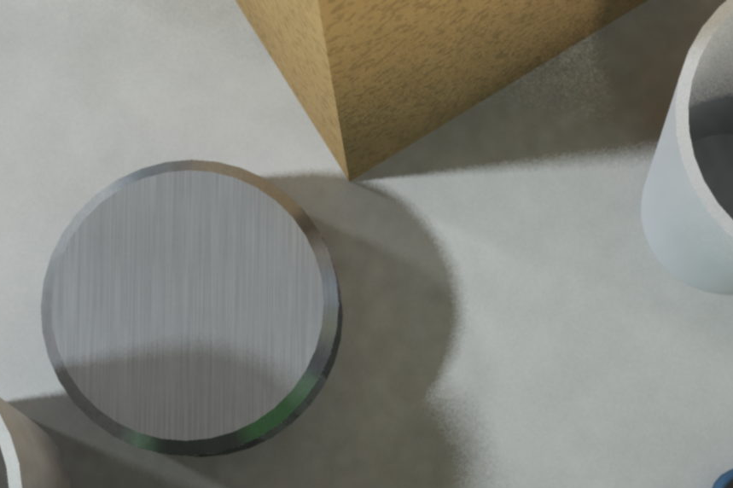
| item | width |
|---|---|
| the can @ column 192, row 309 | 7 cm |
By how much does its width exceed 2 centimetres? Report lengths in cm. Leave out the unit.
5
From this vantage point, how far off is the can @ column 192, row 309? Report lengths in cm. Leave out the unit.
31.7
